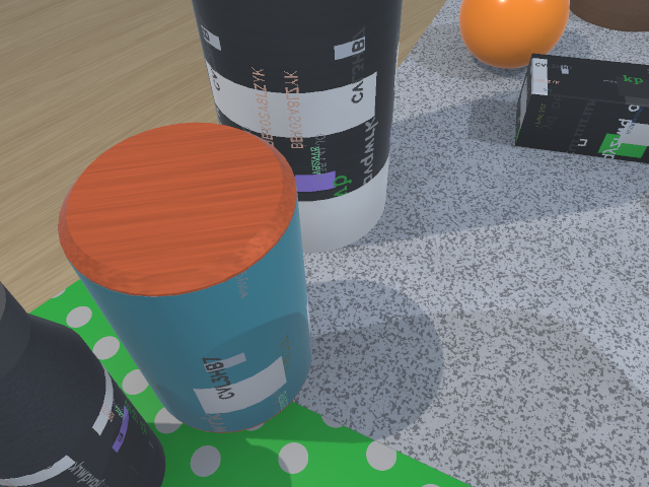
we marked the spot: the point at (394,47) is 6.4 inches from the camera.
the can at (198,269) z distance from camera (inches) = 4.1
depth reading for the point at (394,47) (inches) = 6.4
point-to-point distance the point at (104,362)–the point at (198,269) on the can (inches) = 3.9
